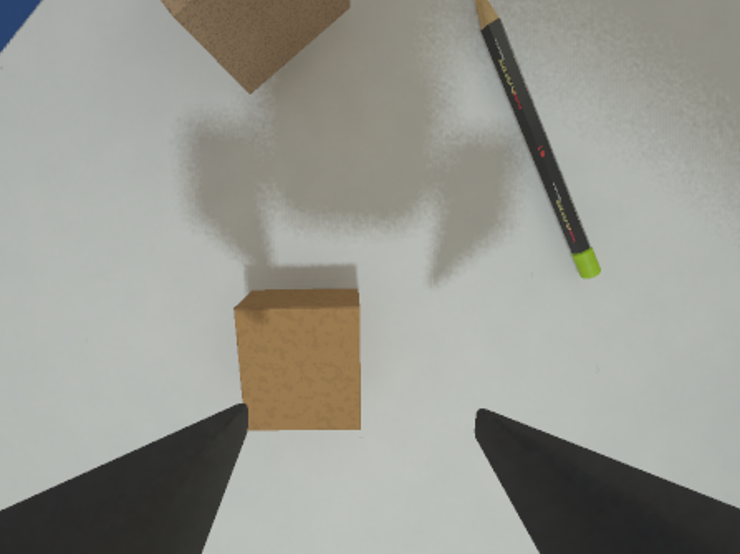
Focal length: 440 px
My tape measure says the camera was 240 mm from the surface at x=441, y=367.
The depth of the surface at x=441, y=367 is 240 mm.
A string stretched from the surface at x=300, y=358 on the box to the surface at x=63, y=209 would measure 144 mm.
